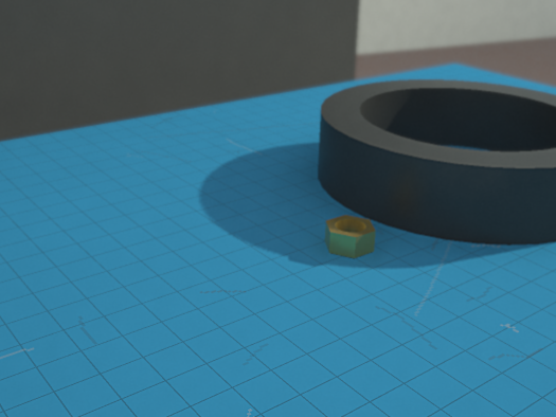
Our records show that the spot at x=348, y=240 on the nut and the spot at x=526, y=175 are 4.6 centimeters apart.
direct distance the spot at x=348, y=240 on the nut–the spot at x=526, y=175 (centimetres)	4.6
